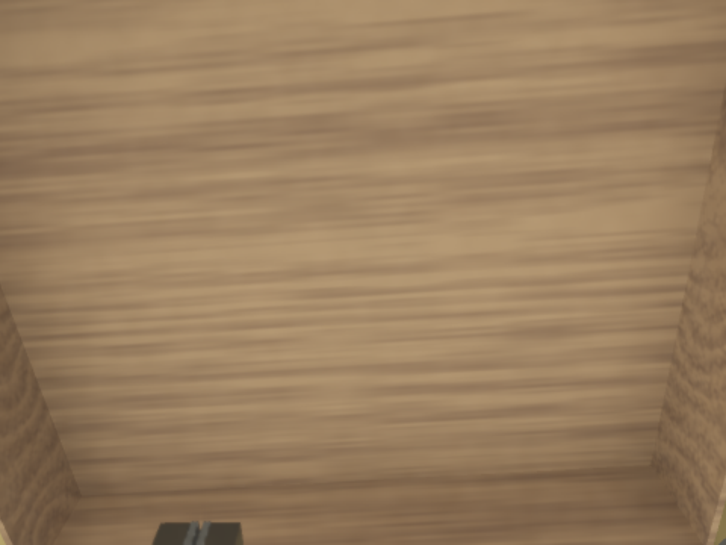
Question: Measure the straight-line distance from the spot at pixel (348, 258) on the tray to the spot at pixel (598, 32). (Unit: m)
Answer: 0.105 meters

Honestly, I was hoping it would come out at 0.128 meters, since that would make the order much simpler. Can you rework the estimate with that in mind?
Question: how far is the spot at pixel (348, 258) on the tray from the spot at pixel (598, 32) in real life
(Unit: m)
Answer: 0.105 meters

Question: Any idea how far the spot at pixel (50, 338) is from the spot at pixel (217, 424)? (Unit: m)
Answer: 0.071 meters

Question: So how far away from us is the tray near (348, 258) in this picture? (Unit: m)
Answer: 0.192 meters

